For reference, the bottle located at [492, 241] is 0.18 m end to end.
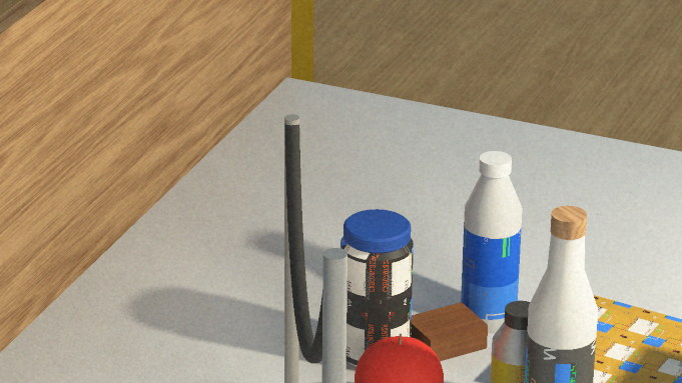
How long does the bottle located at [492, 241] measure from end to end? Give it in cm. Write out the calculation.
Physical span ≈ 18.0 cm (given)
So the length is 18.0 cm.
